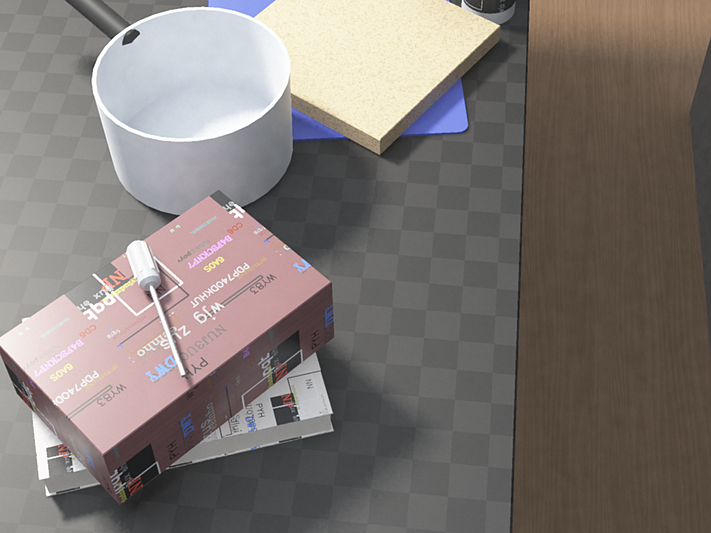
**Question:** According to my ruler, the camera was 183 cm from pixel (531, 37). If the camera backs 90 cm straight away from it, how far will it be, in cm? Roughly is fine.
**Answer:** 273 cm.

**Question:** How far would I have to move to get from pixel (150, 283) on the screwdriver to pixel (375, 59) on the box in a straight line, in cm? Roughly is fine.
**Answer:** 31 cm.

